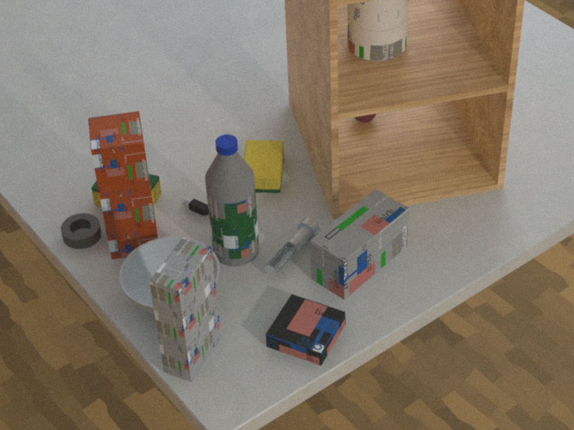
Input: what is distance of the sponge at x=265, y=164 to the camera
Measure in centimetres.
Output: I'd say 186 centimeters.
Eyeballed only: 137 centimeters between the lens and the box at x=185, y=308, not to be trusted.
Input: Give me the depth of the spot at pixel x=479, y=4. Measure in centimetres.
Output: I'd estimate 176 centimeters.
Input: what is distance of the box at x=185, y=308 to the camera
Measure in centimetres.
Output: Looks like 150 centimeters.
